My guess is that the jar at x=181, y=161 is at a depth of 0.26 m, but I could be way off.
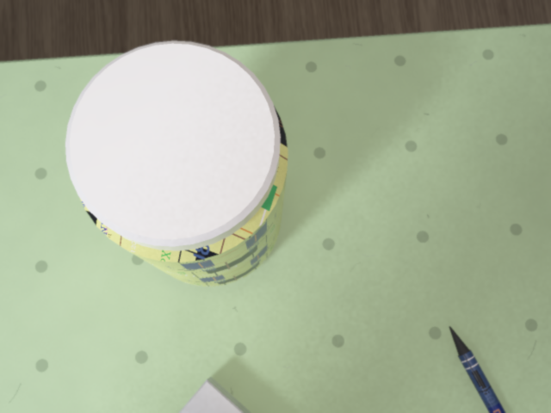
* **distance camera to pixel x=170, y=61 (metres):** 0.211
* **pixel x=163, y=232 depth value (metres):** 0.2
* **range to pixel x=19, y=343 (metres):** 0.333
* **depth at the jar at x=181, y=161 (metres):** 0.204
